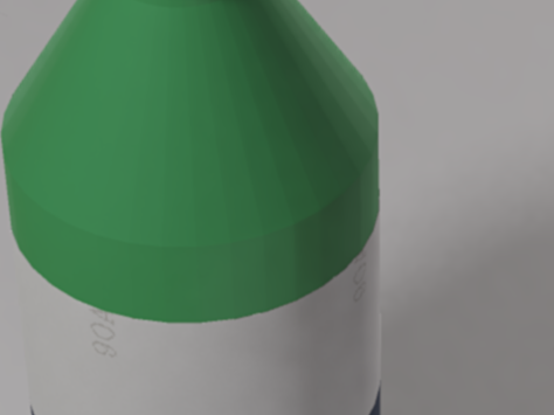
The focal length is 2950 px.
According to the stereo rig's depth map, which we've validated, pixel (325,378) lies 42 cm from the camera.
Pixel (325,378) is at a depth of 42 cm.
